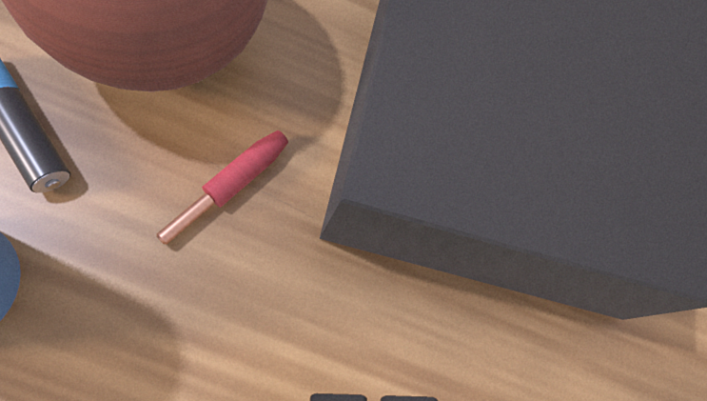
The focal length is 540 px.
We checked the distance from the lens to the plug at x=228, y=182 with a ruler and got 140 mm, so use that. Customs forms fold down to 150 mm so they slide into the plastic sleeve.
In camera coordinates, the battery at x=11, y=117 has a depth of 132 mm.
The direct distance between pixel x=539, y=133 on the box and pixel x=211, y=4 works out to 80 mm.
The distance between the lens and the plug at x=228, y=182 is 140 mm.
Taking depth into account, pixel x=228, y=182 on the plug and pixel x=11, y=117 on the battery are 54 mm apart.
